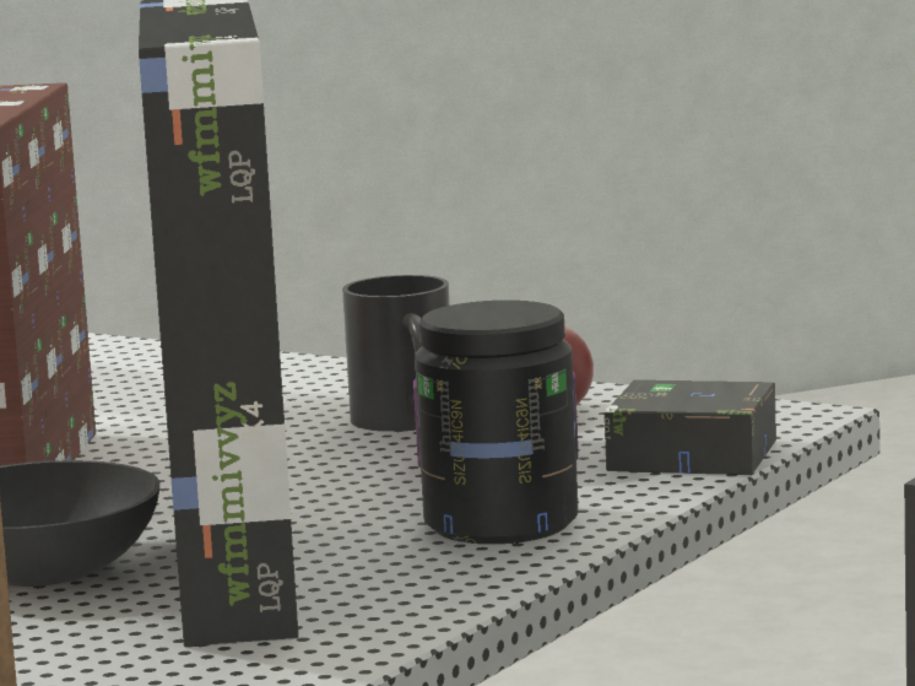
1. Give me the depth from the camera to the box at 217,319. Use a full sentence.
Seen from the camera, the box at 217,319 lies at a depth of 142 centimetres.
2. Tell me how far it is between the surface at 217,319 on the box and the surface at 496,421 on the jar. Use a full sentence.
The straight-line distance between the surface at 217,319 on the box and the surface at 496,421 on the jar is 21 centimetres.
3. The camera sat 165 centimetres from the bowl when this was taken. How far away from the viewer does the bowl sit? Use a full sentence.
The range from the camera to the bowl is 165 centimetres.
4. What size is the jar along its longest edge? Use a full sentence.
The overall length of the jar works out to 13 centimetres.
